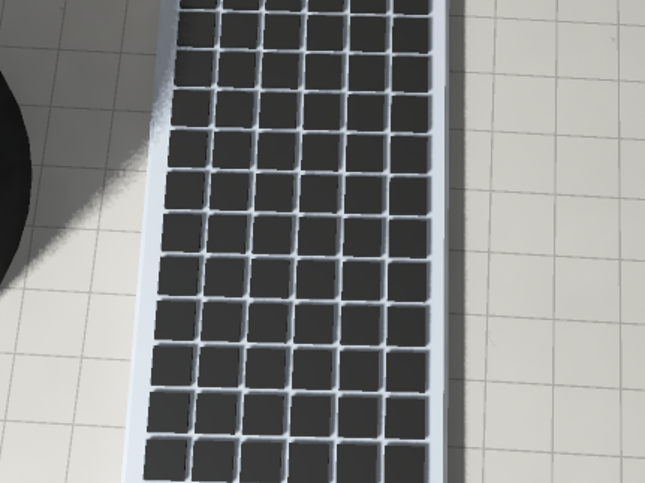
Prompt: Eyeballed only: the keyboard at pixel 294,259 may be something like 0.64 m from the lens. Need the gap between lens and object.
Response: 0.511 m.

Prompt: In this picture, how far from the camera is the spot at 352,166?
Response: 0.52 m.

